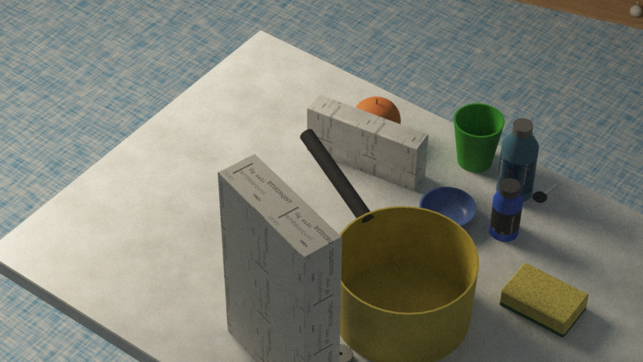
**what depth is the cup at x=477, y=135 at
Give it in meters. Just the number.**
2.3

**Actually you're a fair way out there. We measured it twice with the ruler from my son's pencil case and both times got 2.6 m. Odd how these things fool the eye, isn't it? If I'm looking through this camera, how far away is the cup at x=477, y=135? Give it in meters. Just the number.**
2.6

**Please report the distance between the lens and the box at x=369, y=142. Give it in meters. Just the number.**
2.52

